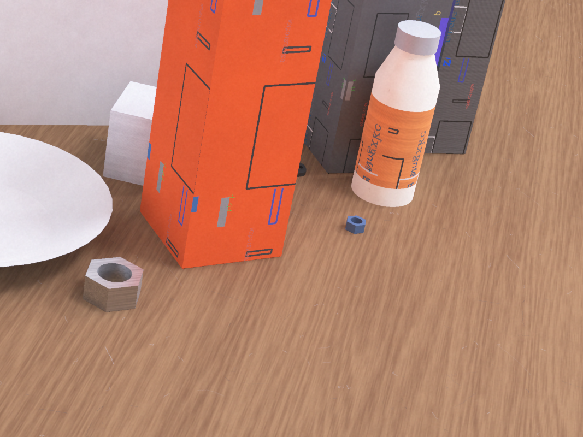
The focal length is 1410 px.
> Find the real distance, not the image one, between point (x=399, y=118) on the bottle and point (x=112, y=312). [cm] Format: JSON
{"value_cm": 26}
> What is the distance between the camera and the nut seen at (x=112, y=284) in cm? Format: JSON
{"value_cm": 83.6}
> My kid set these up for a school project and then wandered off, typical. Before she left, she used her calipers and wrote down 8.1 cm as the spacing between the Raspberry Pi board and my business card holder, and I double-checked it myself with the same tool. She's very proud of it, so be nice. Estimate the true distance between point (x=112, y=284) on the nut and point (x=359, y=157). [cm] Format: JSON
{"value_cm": 25}
